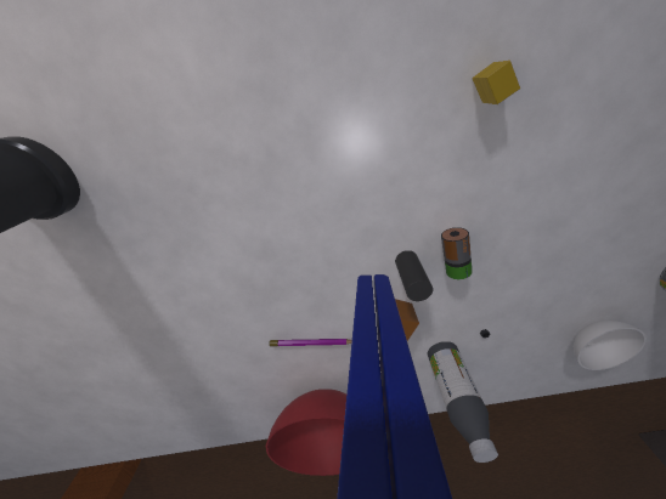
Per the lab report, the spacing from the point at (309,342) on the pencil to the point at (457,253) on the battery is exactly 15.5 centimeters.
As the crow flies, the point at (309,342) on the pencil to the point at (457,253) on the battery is 15.5 centimeters.
